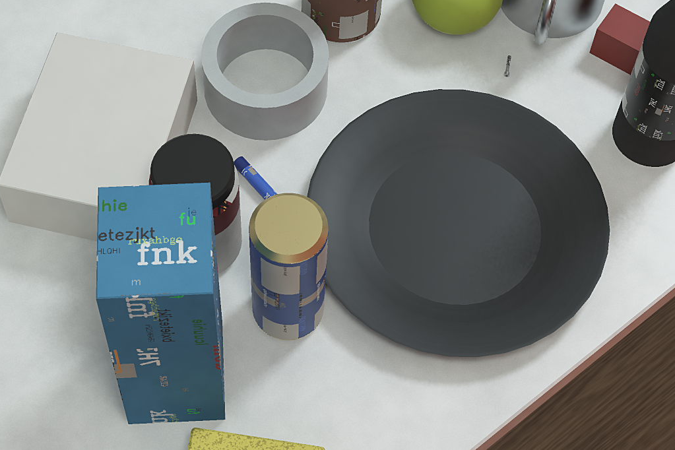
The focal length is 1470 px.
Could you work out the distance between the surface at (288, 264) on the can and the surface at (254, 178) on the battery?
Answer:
about 17.9 cm
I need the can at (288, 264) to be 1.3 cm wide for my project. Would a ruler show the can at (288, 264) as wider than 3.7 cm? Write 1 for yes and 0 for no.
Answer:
1
